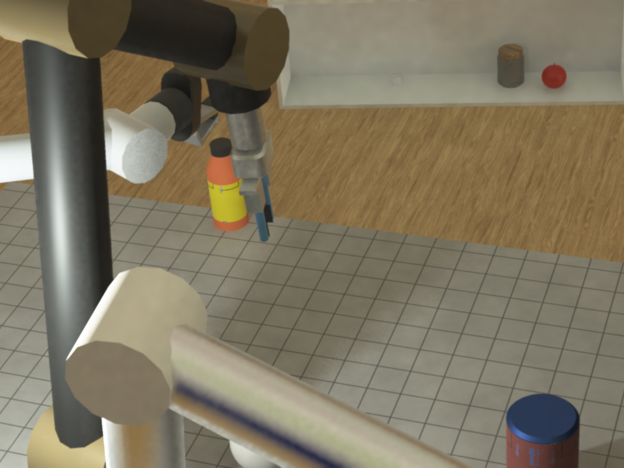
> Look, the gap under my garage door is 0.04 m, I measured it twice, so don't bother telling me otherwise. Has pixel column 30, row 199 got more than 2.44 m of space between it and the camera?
nope
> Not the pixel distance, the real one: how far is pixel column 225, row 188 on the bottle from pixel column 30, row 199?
~0.33 m
